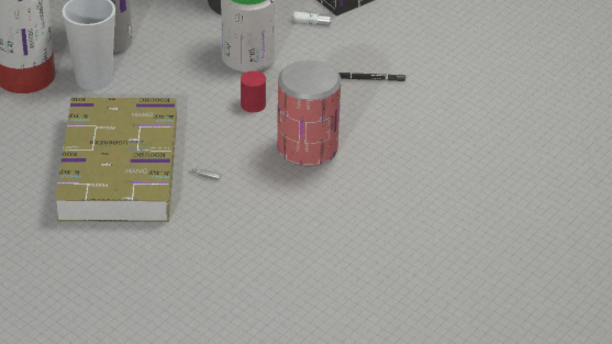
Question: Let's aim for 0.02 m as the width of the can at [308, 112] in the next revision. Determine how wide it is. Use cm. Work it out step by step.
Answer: Depth ≈ 188.0 cm
Edges: (278, 112), (339, 113)
Apparent span = √((339 − 278)² + (113 − 112)²) = 61 px
Focal length ≈ 1600 px
Physical span = depth × apparent span ÷ focal length = 188.0 × 61 ÷ 1600 = 7.2 cm
